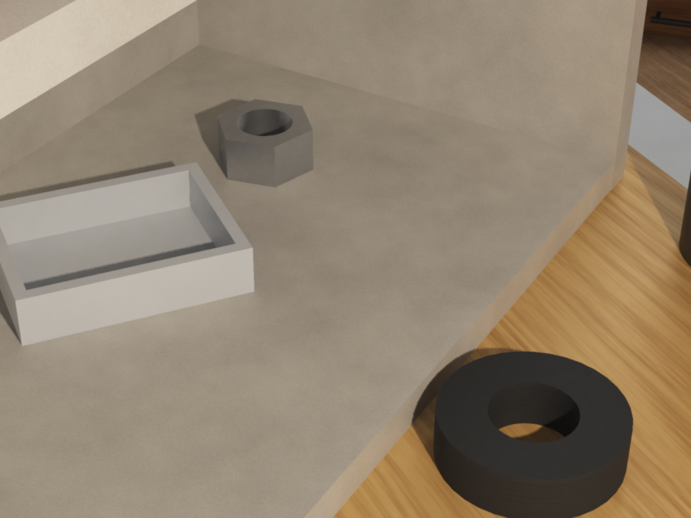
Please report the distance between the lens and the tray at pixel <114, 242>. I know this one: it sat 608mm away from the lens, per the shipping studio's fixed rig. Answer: 608mm
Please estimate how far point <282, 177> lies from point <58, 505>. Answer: 217mm
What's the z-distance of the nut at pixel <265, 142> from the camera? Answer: 642mm
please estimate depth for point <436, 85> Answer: 704mm
